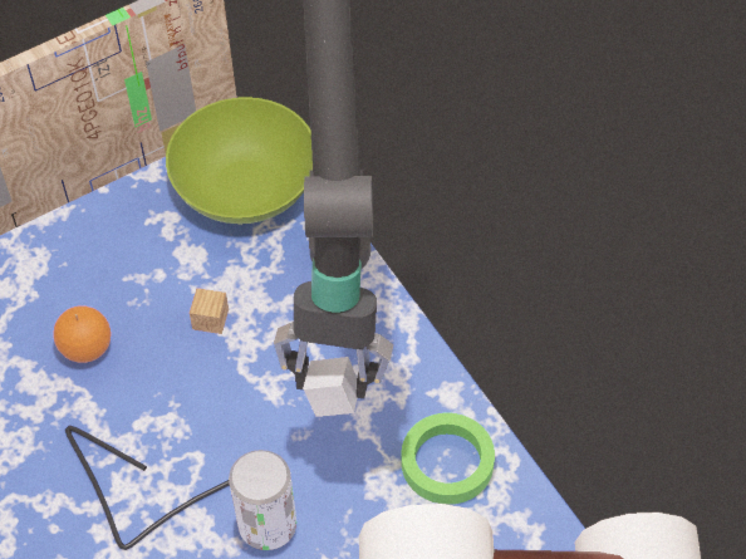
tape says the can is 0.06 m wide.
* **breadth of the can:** 0.06 m.
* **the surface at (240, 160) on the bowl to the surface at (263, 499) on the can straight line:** 0.52 m.
